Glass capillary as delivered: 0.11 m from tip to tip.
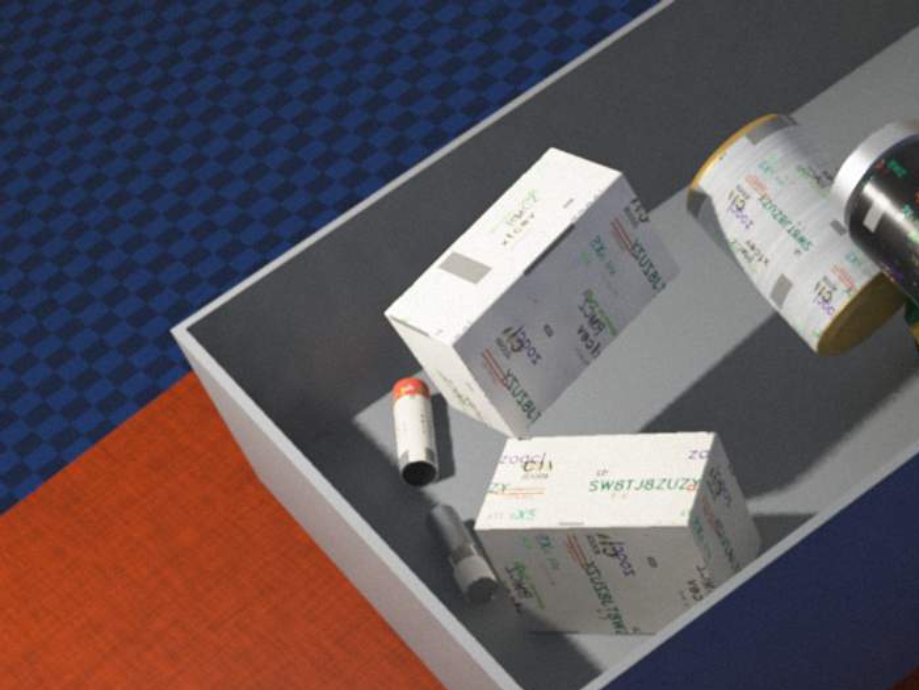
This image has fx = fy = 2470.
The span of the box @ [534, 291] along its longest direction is 0.14 m.
